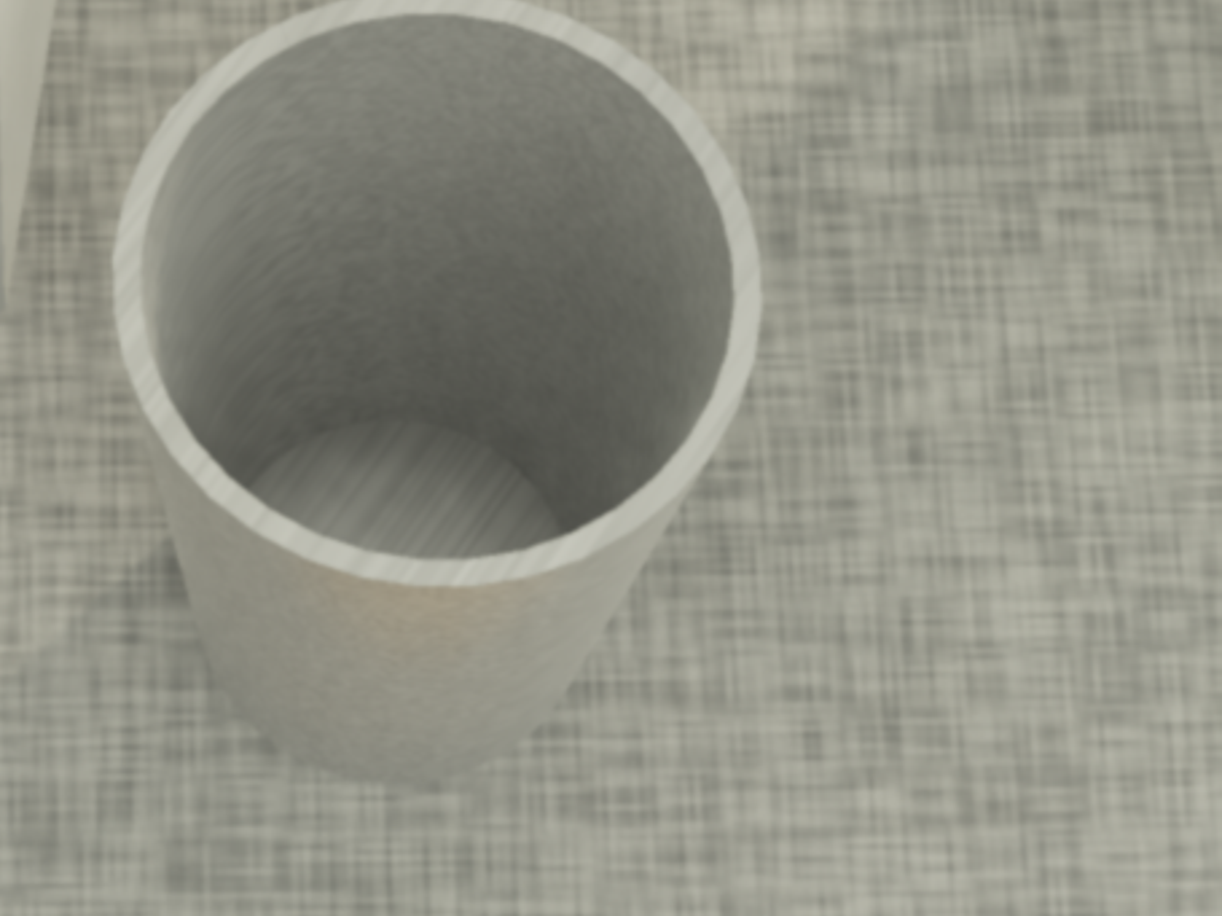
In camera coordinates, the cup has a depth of 72.5 cm.
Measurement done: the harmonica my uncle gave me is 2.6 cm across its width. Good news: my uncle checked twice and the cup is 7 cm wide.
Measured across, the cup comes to 7 cm.
